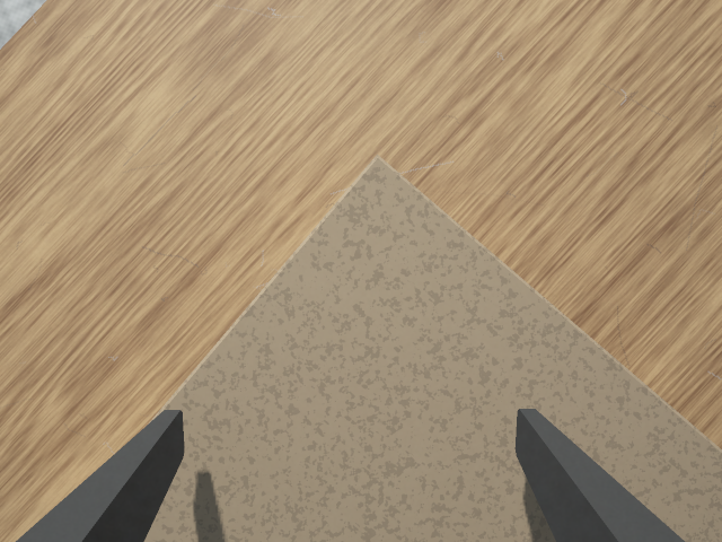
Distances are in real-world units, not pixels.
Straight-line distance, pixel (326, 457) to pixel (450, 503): 35 millimeters.
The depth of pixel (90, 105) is 214 millimeters.
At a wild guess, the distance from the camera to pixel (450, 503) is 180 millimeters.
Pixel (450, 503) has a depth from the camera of 168 millimeters.
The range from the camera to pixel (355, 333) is 167 millimeters.
